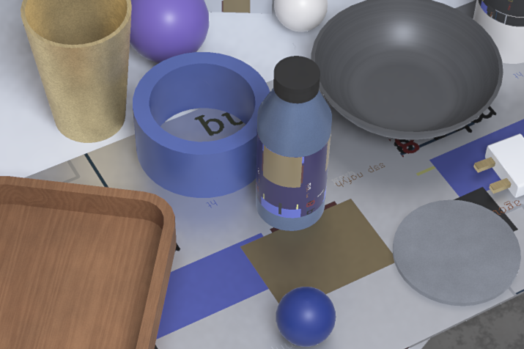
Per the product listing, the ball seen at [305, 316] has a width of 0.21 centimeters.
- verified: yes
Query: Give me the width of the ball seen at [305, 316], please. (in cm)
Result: About 3.9 centimeters, going by the photo. Is 0.21 centimeters a typo?
